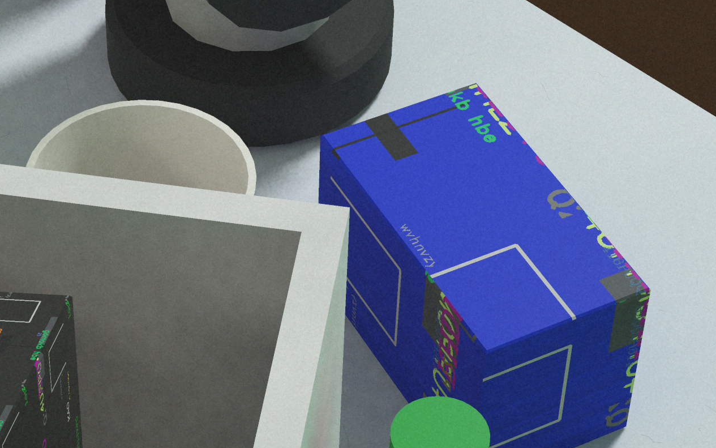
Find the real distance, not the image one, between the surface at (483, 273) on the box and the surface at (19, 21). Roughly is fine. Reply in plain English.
They're about 31 centimeters apart.
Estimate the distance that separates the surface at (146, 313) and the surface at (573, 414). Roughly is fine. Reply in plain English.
roughly 19 centimeters
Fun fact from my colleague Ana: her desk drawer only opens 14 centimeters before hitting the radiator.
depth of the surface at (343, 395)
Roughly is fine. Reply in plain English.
Depth: 92 centimeters.
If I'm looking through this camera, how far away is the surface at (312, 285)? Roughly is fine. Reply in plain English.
That's 72 centimeters.
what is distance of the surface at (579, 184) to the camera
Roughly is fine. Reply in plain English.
I'd estimate 100 centimeters.
